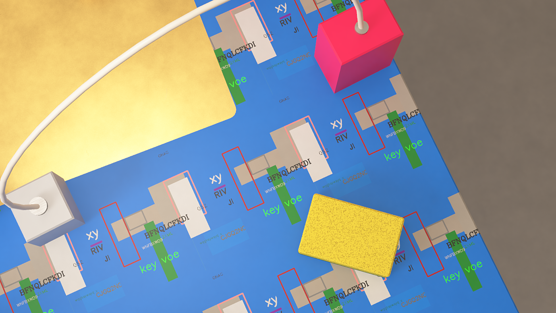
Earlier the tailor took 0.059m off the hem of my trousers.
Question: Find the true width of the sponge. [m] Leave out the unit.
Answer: 0.074

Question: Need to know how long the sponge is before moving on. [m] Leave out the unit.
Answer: 0.111

